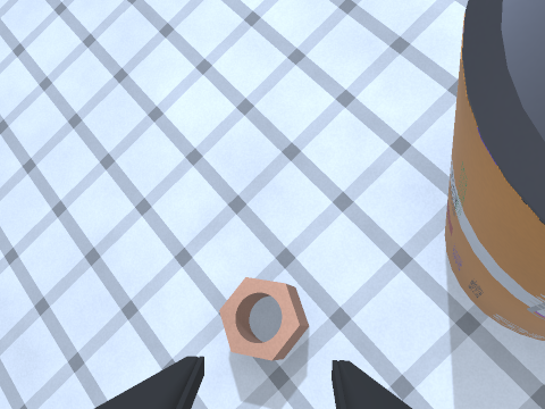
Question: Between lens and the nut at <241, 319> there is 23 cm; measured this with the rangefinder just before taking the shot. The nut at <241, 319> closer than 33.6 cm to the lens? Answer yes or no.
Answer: yes

